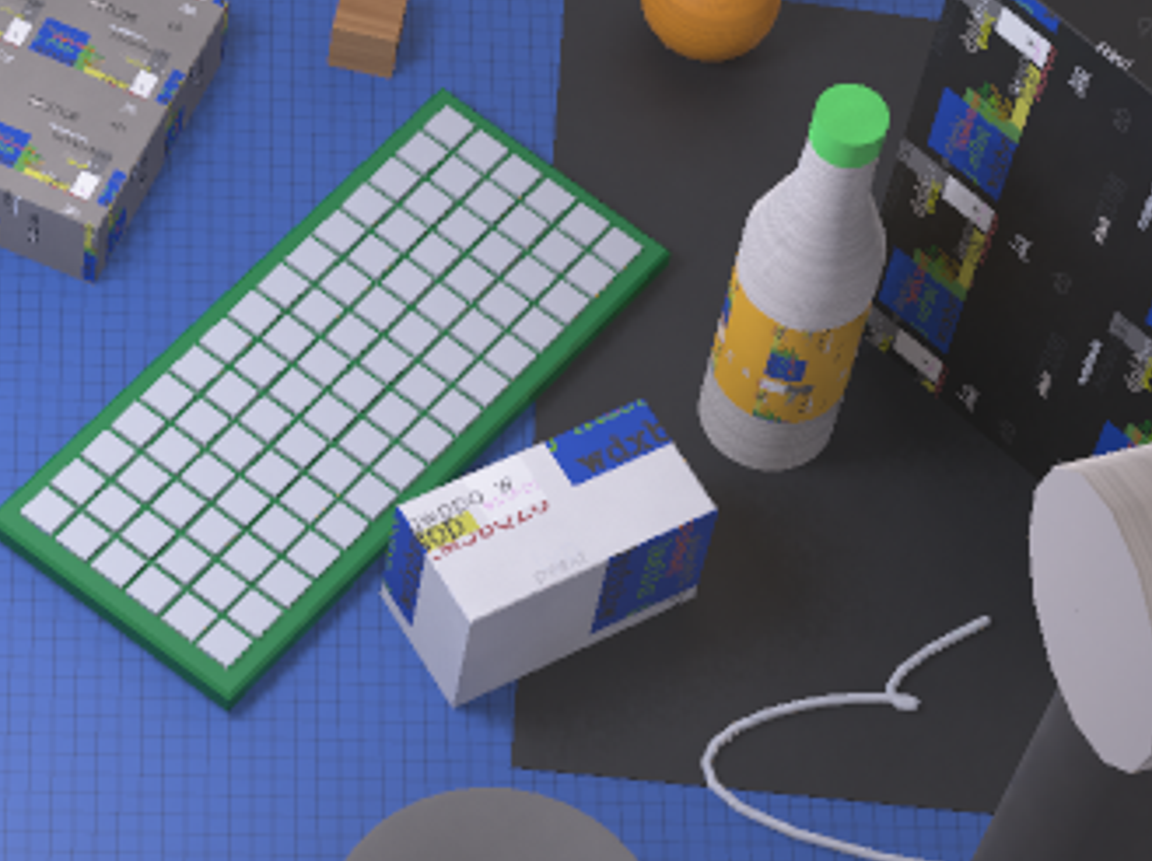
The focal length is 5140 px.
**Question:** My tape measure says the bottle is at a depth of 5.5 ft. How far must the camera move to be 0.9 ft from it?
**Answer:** 4.6 ft.

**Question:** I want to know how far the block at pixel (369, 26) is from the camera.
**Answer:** Around 5.9 ft.

